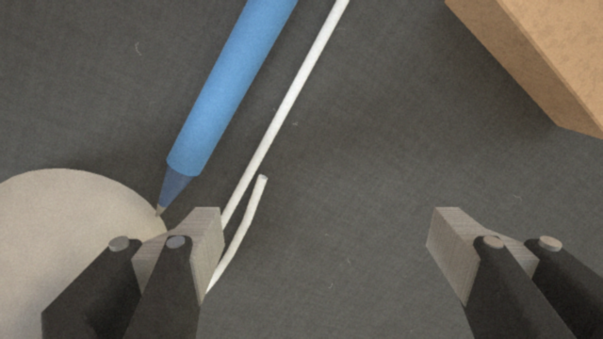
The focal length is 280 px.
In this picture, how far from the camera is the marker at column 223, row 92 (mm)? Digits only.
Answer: 102
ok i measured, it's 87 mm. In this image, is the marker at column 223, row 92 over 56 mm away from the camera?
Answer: yes
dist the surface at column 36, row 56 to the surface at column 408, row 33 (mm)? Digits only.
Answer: 121
